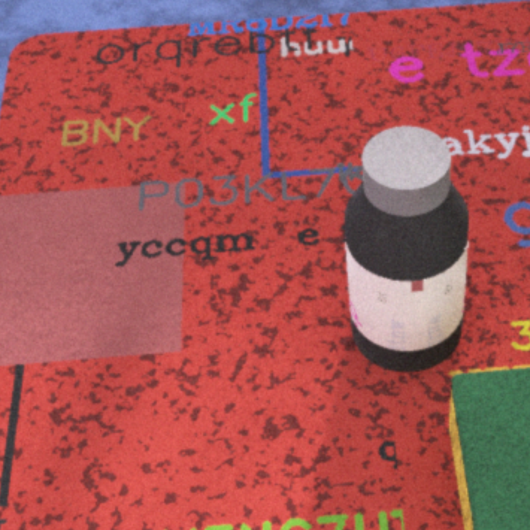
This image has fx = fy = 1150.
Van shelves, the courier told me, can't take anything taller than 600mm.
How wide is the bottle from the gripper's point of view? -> roughly 43mm
